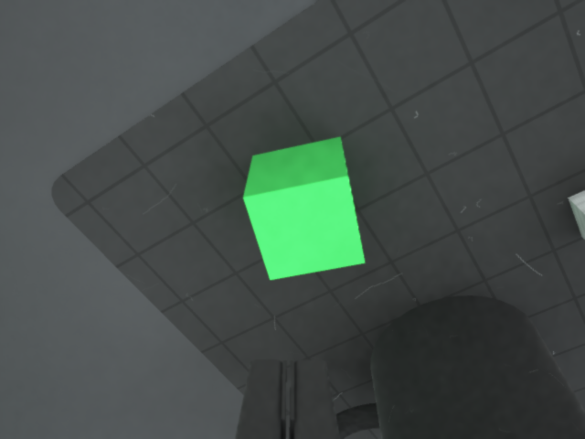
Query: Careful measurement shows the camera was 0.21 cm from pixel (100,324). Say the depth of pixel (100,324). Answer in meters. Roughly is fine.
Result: Roughly 0.21 m. The 0.21 cm figure must have the wrong number or unit.
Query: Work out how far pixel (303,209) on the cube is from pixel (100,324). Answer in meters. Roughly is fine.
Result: About 0.12 m.
